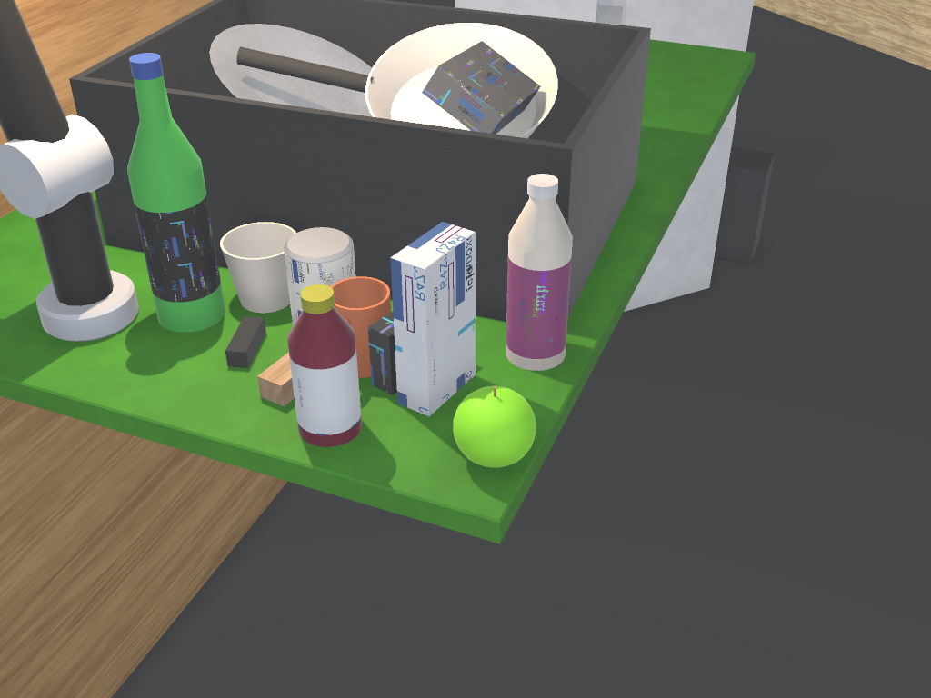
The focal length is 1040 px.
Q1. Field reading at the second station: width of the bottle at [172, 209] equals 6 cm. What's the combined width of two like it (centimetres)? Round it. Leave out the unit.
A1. 12

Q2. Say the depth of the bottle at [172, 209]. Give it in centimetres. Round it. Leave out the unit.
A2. 86

